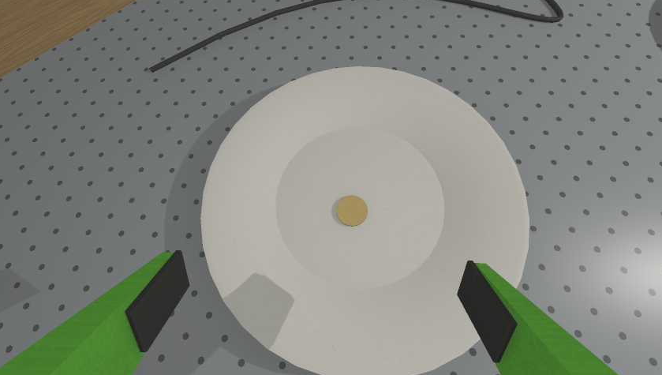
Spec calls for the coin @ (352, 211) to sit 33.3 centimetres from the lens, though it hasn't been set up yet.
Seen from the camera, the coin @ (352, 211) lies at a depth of 16.4 centimetres.
